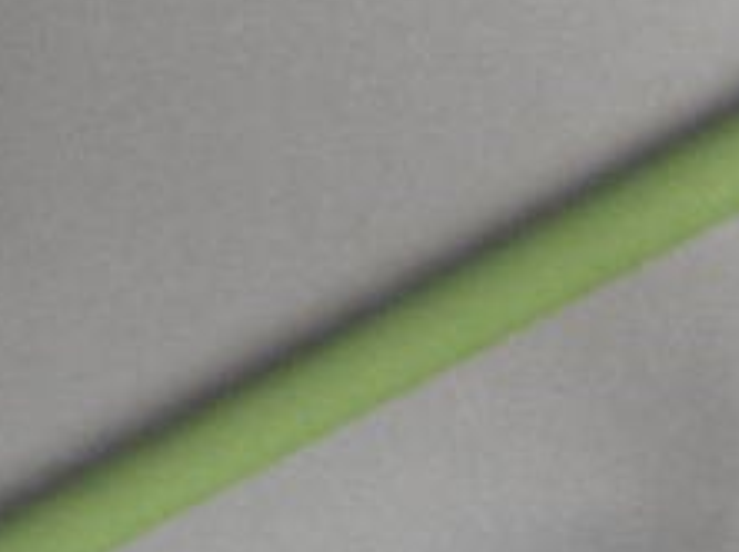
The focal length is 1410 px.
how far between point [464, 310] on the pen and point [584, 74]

approximately 2.1 cm

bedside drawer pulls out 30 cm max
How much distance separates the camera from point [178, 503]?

approximately 11.8 cm

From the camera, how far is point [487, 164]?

approximately 11.4 cm

